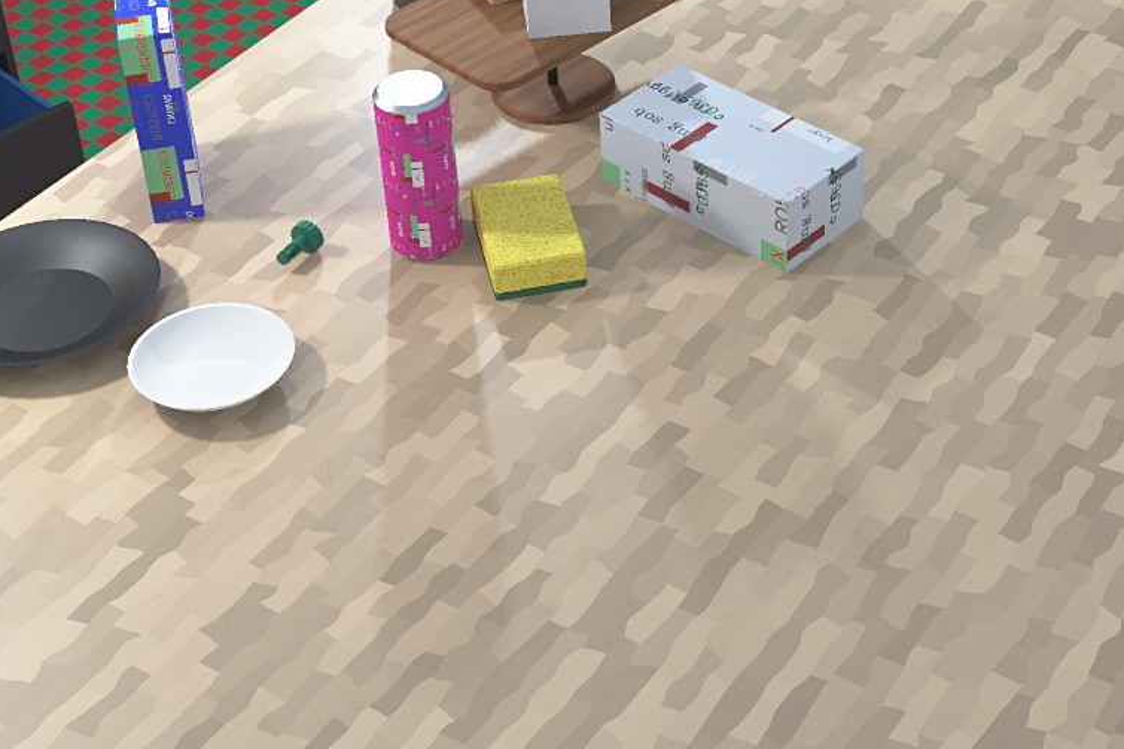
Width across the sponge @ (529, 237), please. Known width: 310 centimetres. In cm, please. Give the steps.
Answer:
310 centimetres can't be right, so I'll go by the picture.
Distance ≈ 155.4 cm
Edge pixels: (480, 245), (577, 228)
Span in the image = √((577 − 480)² + (245 − 228)²) = 98 px
Focal length ≈ 2200 px
True span = distance × span in the image / focal length = 155.4 × 98 / 2200 = 6.9 cm
